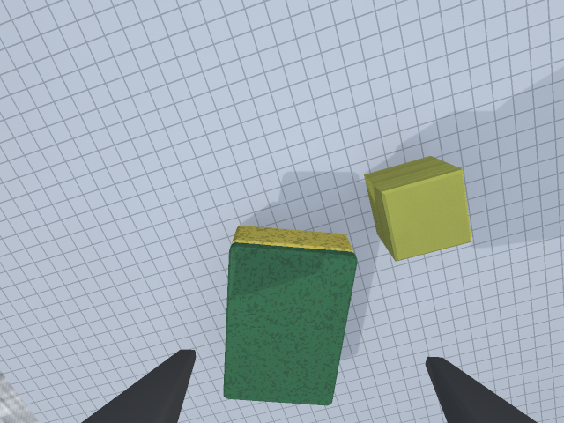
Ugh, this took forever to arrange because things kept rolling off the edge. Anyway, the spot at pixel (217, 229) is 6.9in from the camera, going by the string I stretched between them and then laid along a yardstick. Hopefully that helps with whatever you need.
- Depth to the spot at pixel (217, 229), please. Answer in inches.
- 6.9in
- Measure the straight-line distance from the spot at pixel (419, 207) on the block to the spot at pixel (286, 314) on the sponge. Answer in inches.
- Approx. 3in
